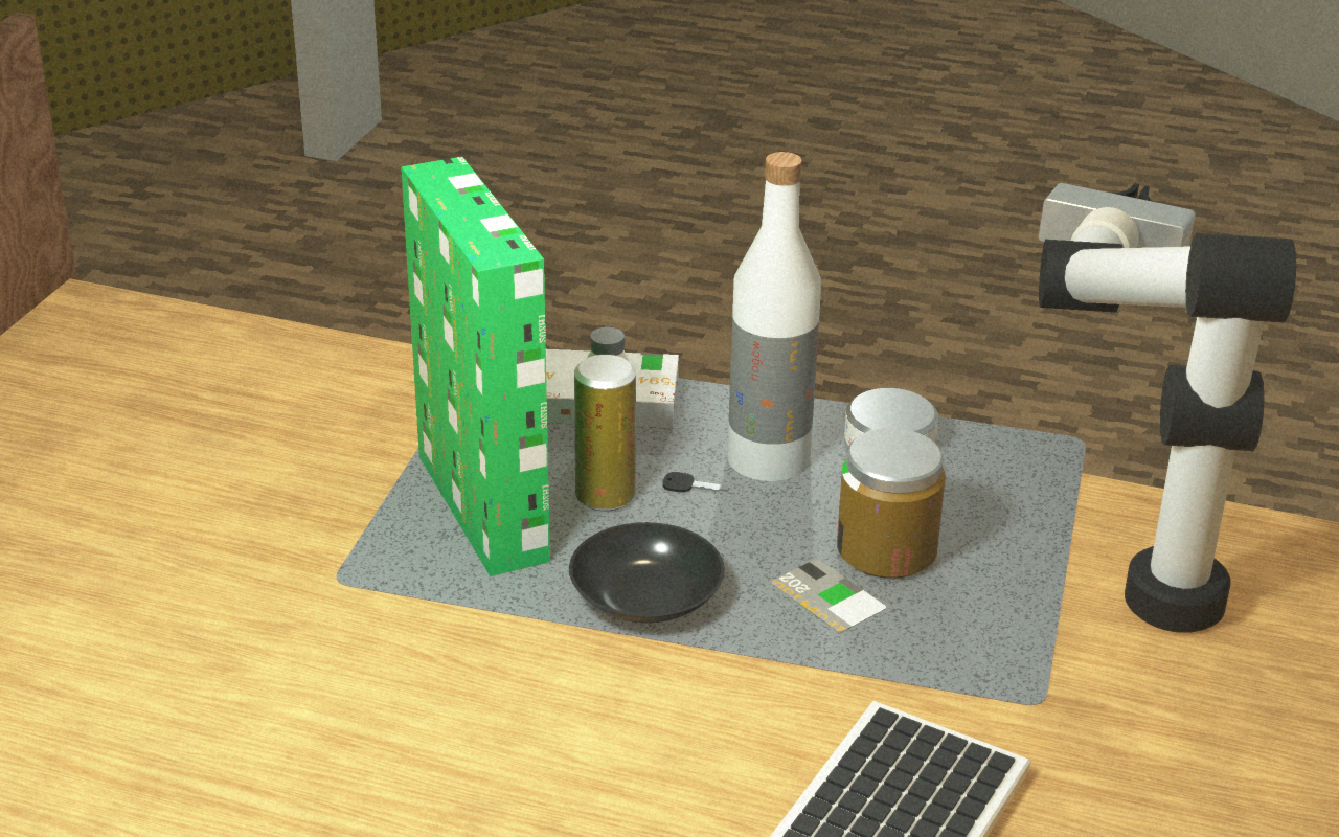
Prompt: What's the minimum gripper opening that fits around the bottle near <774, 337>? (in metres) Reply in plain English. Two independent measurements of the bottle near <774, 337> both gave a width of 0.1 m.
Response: 0.1 m wide.

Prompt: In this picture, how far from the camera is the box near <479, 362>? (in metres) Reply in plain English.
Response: The depth is 2.17 m.

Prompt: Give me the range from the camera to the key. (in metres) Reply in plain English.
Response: The depth is 2.47 m.

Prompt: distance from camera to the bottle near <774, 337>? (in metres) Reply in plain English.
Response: The depth is 2.38 m.

